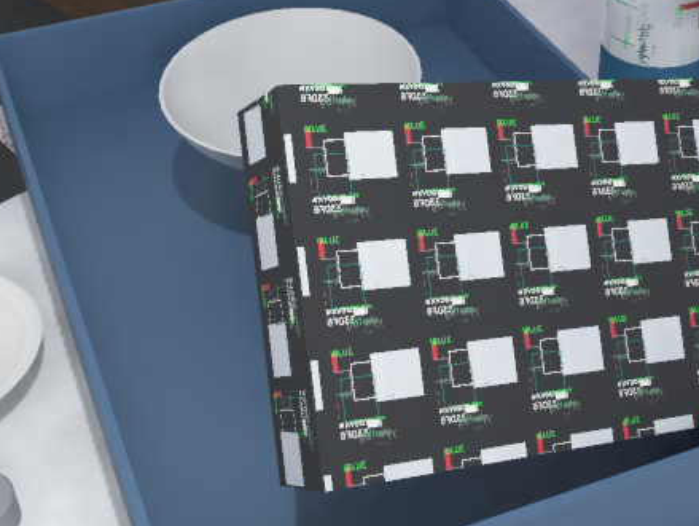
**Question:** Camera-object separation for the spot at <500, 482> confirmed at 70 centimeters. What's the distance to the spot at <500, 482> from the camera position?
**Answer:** 70 centimeters

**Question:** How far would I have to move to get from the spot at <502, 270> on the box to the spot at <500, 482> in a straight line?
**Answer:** ~14.5 centimeters

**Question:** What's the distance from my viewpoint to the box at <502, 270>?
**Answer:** ~61.8 centimeters

